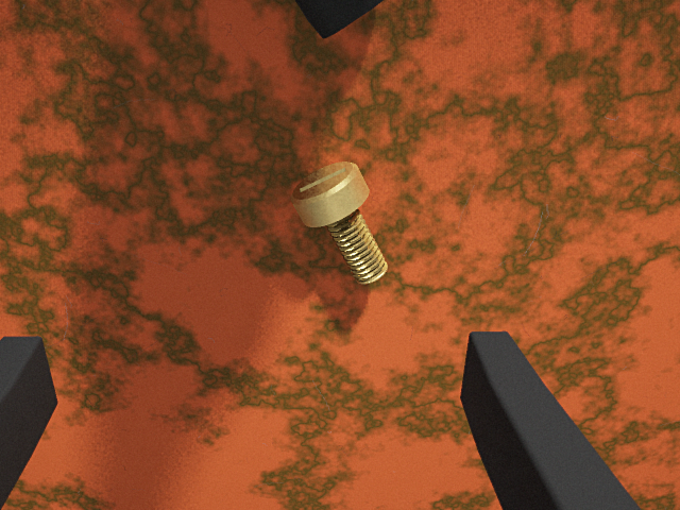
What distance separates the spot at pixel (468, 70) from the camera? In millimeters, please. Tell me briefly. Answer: Around 191 mm.
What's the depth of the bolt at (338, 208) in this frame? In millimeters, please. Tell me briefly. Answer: 186 mm or so.
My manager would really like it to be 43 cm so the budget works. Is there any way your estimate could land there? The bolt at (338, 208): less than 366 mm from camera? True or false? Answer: true
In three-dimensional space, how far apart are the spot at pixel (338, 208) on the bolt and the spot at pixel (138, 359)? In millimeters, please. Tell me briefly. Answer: Looks like 106 mm.
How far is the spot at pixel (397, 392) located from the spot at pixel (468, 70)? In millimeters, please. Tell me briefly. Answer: Straight line: 124 mm.
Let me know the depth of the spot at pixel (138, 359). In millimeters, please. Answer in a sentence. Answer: It's roughly 237 mm from the lens.
